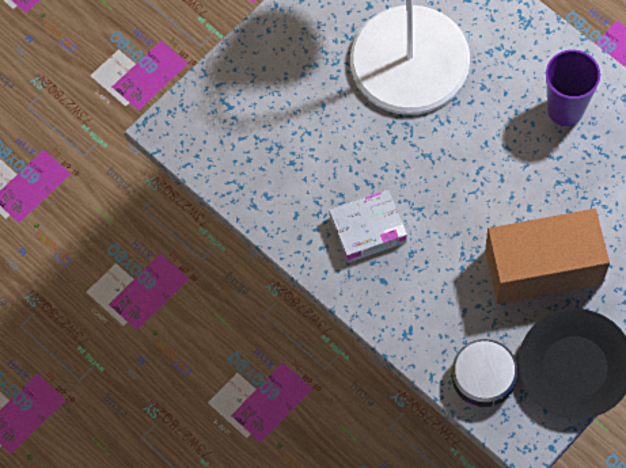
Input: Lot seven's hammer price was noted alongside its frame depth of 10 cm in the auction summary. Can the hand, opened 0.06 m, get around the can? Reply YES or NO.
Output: NO
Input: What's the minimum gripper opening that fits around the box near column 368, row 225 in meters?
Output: 0.09 m
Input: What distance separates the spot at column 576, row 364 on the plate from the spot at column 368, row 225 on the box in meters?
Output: 0.33 m
